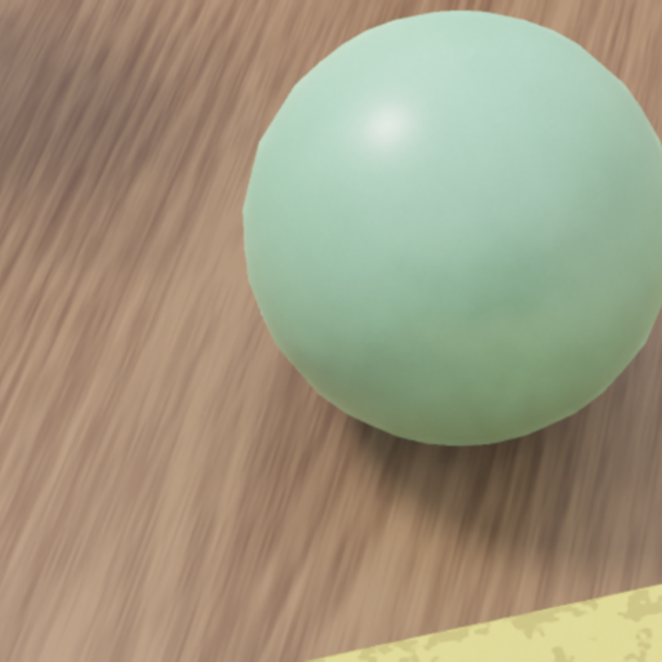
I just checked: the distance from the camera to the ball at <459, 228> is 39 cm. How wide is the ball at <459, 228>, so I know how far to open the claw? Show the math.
Depth ≈ 39.0 cm (from the question)
Opposite edges: (260, 140), (656, 312)
Apparent size = √((656 − 260)² + (312 − 140)²) = 432 px
Focal length ≈ 2580 px
True size = depth × apparent size ÷ focal length = 39.0 × 432 ÷ 2580 = 6.5 cm
